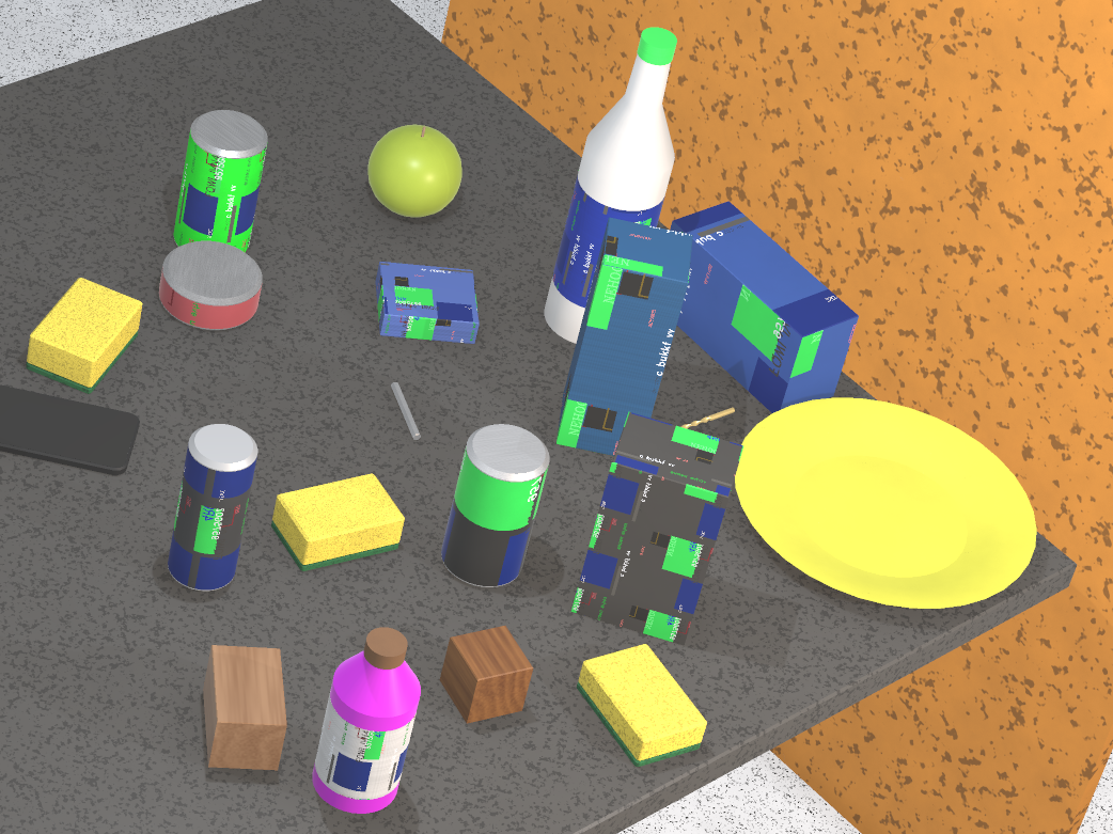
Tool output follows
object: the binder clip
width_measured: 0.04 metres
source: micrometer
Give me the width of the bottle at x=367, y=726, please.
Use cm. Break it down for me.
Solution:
Depth ≈ 262.3 cm
Opposite edges: (325, 710), (411, 729)
Apparent size = sqrt((411 - 325)^2 + (729 - 710)^2) = 88 px
Focal length ≈ 3630 px
Physical size = depth * apparent size / focal length = 262.3 * 88 / 3630 = 6.4 cm
